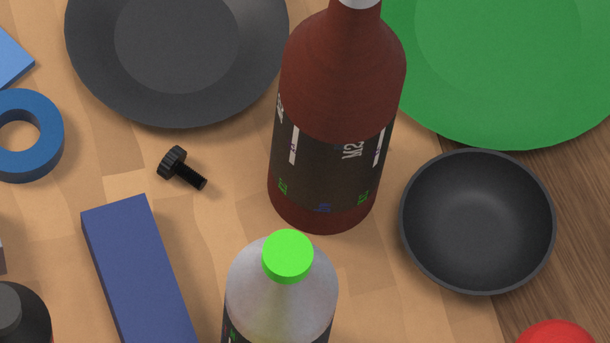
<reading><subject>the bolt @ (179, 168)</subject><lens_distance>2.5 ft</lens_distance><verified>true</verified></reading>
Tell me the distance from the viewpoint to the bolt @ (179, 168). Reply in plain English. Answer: 2.5 ft.
